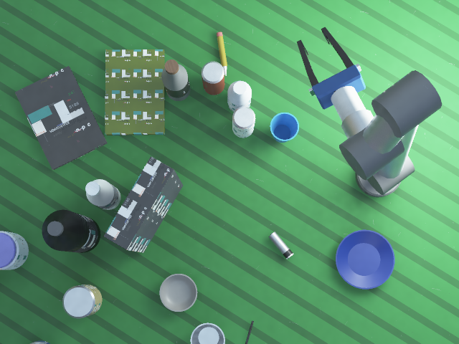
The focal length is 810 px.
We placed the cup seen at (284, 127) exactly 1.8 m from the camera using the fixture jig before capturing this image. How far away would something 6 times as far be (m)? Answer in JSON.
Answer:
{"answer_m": 10.8}
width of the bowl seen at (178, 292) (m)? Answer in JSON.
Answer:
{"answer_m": 0.08}
